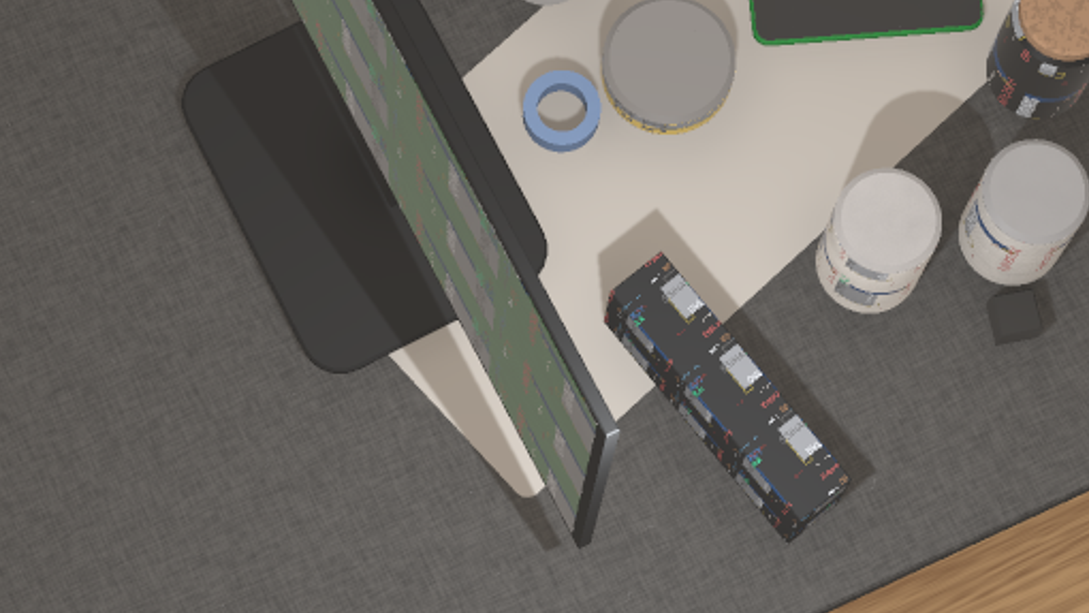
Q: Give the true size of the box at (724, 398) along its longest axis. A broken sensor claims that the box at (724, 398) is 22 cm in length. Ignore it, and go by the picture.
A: 19 cm.
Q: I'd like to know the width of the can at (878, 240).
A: 6 cm.
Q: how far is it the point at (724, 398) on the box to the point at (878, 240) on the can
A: 13 cm.
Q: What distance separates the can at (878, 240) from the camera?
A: 247 cm.
